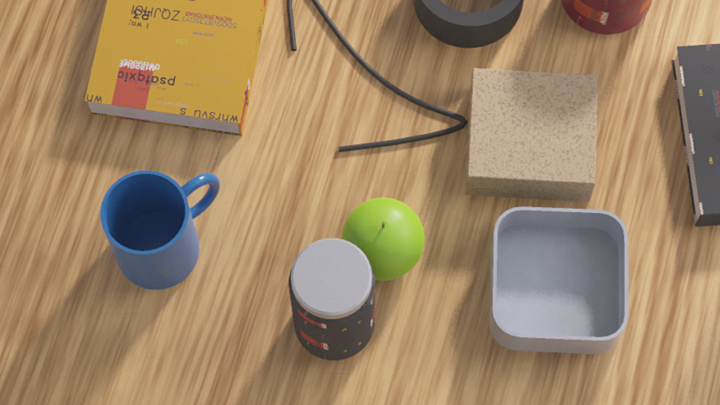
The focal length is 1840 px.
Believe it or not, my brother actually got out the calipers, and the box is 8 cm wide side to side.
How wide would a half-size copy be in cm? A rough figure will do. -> It works out to 4 cm.
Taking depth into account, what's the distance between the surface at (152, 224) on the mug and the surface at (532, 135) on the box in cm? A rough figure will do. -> 25 cm
